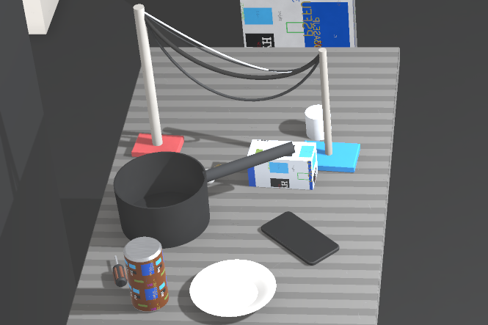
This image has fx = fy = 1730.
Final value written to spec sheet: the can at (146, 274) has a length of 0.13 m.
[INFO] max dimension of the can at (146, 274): 0.13 m
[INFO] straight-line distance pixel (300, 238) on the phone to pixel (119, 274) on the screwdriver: 0.32 m
